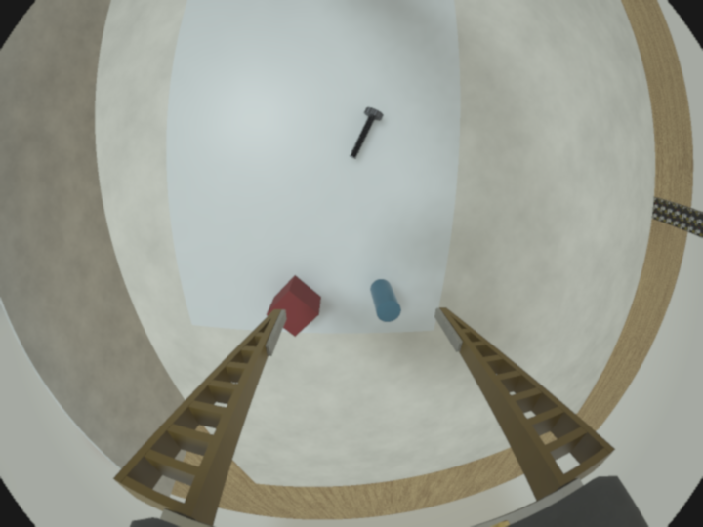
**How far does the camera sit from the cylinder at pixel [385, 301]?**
Approx. 18.7 centimetres

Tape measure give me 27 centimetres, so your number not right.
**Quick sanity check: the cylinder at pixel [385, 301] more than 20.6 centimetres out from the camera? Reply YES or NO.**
YES

